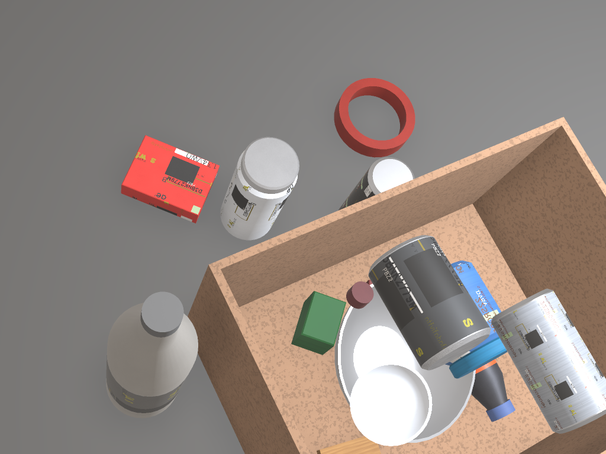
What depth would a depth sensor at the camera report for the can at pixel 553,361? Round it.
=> The camera is 74 centimetres from the can at pixel 553,361.
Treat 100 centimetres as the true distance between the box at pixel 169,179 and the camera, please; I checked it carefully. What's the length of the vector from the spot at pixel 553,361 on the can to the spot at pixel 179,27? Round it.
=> Straight line: 66 centimetres.
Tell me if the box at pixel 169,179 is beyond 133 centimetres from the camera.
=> no
